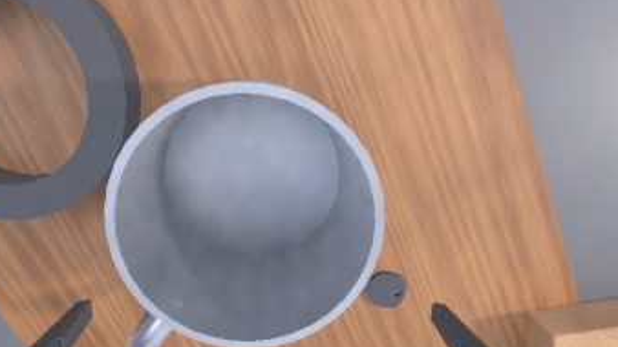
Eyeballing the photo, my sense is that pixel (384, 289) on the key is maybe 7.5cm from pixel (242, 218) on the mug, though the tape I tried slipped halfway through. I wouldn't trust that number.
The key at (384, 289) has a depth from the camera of 23.8cm.
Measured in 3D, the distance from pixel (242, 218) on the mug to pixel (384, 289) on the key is 8.2cm.
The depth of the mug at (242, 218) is 22.2cm.
